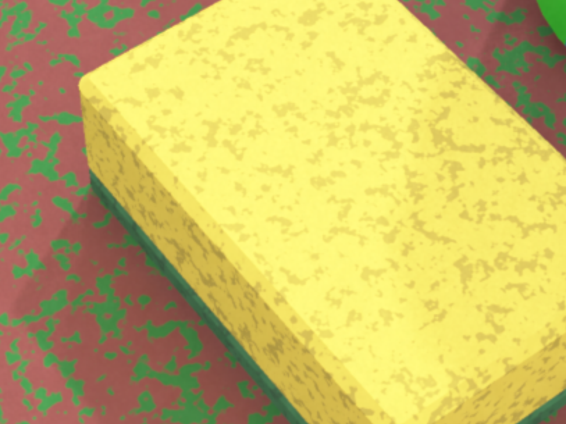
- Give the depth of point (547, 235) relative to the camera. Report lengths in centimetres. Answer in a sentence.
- Along the camera's viewing axis, point (547, 235) is 28.8 centimeters out.
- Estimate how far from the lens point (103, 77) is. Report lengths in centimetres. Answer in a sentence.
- The distance between the lens and point (103, 77) is 30.6 centimeters.
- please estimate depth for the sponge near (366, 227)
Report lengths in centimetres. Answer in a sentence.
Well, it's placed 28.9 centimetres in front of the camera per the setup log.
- Measured from the camera, the sponge near (366, 227) is 28.9 centimeters away.
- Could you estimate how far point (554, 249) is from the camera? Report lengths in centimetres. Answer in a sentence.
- Measured from the camera, point (554, 249) is 28.7 centimeters away.
